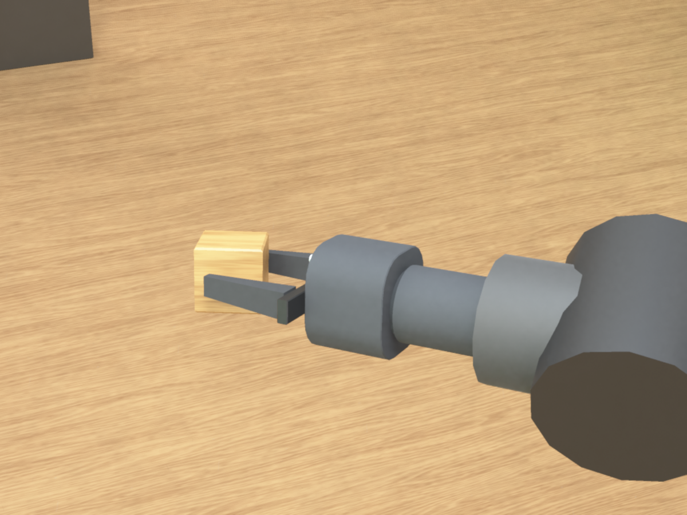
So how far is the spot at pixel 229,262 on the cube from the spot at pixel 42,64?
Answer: 194.4 cm
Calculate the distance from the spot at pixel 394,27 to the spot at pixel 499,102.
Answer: 34.5 cm
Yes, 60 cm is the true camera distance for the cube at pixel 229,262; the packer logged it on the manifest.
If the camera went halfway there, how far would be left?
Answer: 30 cm
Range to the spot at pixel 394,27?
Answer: 264 cm
